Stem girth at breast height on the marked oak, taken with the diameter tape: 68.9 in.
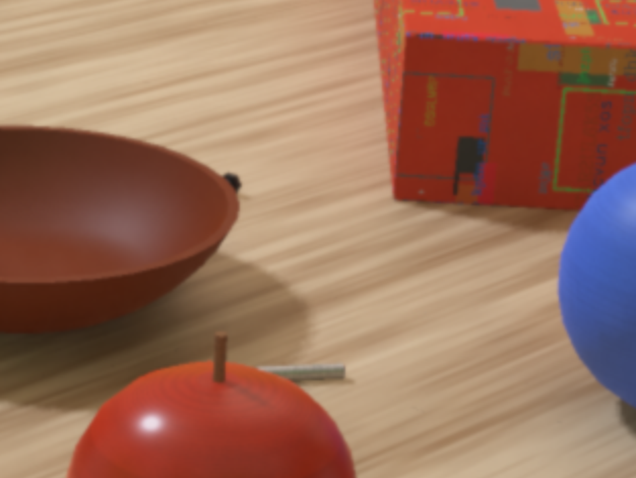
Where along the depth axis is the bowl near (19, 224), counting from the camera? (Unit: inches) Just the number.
27.2
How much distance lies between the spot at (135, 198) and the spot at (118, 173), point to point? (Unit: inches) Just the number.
0.4
